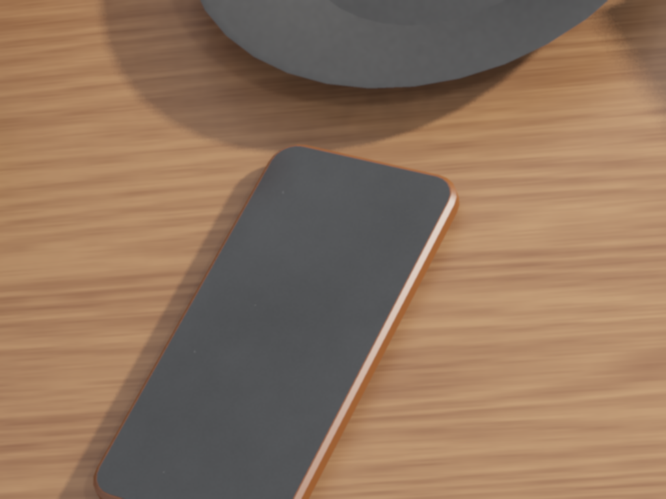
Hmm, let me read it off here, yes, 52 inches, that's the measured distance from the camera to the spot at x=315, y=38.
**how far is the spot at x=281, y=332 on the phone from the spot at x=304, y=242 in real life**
1.9 inches.

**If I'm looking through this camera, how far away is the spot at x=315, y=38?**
52 inches.

